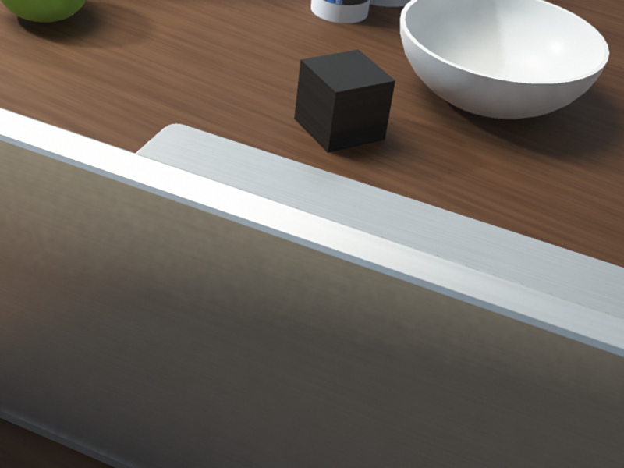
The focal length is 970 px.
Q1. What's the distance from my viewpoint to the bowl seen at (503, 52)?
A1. 73 cm

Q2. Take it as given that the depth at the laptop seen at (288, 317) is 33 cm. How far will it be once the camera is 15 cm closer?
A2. 18 cm

